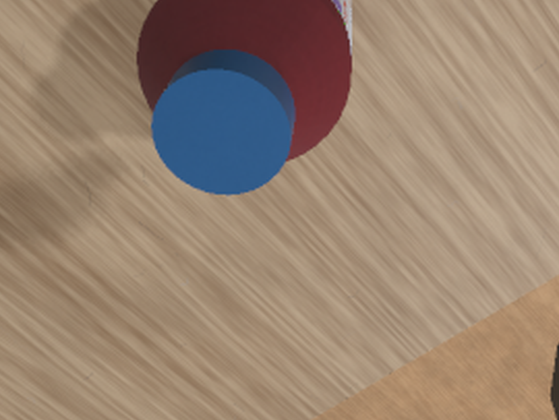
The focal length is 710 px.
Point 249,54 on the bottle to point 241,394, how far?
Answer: Straight line: 249 mm.
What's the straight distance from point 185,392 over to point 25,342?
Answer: 80 mm or so.
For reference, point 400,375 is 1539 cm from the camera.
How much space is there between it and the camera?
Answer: 1539 cm can't be right. It looks like about 1539 mm.
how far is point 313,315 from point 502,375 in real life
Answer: It's about 1303 mm.
